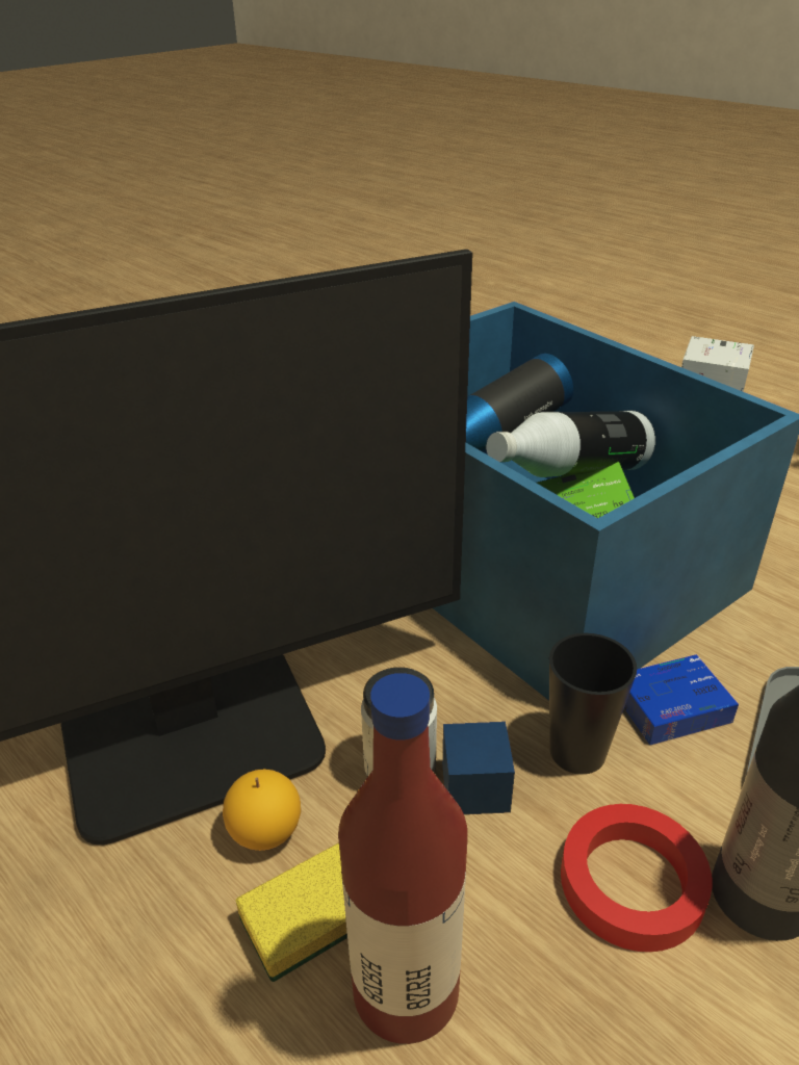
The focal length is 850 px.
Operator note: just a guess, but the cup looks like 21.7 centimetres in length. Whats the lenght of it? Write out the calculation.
Depth ≈ 74.1 cm
Endpoints: (593, 633), (593, 772)
Size in the image = 772 - 633 = 139 px
Physical size = depth * size in the image / focal length = 74.1 * 139 / 850 = 12.1 cm
